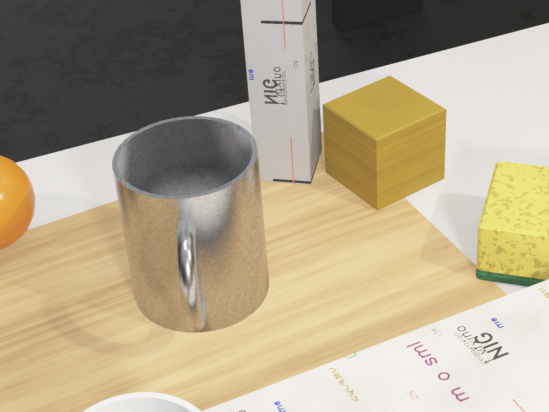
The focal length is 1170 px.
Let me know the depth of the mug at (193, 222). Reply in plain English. About 63 cm.
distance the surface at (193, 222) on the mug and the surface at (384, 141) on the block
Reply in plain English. Approximately 15.9 cm.
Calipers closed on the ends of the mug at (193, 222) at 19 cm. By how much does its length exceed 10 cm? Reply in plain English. That would be 9 cm.
